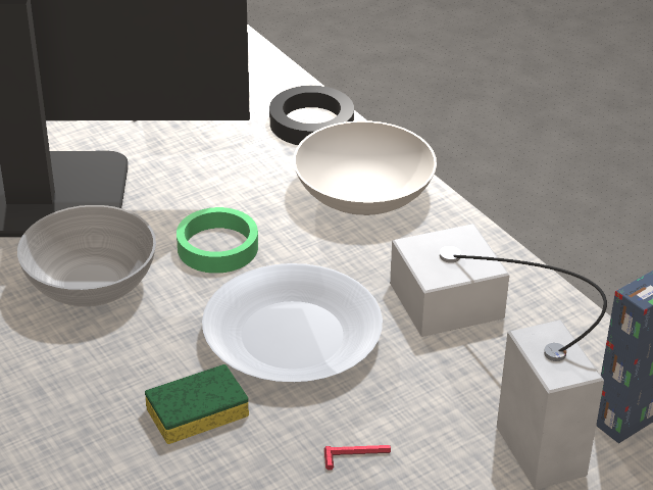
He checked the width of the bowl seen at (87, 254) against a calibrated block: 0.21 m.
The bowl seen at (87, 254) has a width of 0.21 m.
